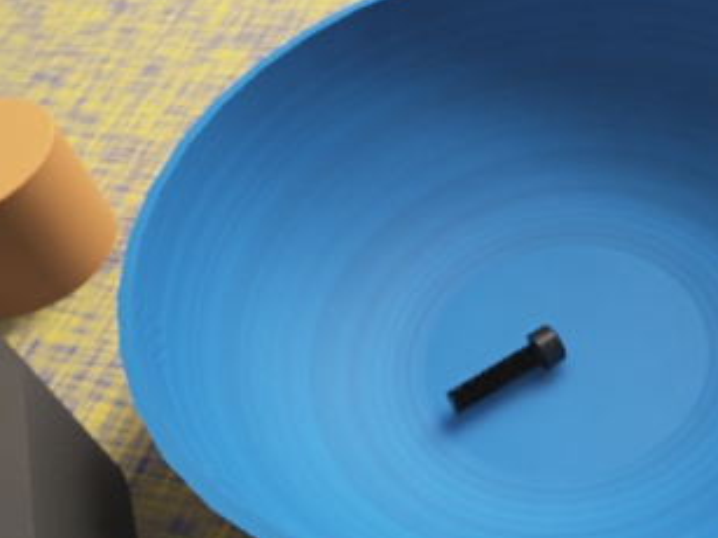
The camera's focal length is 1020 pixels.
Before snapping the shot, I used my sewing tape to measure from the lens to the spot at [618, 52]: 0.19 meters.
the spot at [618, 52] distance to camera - 0.19 meters
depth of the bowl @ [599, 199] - 0.193 meters
